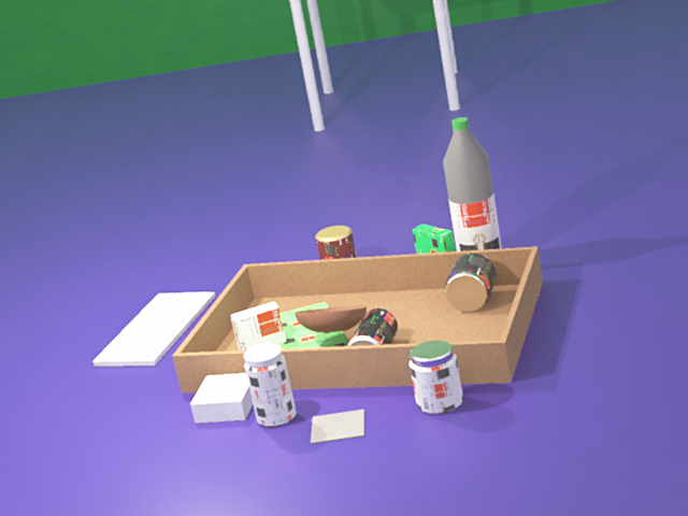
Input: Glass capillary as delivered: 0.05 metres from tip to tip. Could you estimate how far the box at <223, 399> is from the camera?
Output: about 2.38 metres
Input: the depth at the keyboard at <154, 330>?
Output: about 2.76 metres
